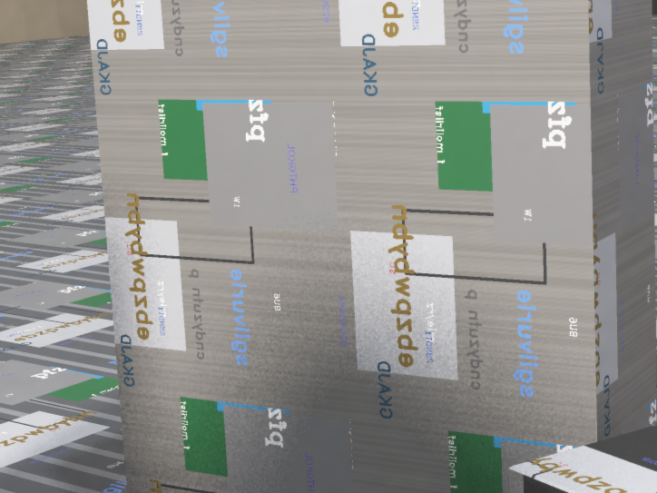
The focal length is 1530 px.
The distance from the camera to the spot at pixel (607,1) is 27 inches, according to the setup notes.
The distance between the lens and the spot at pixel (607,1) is 27 inches.
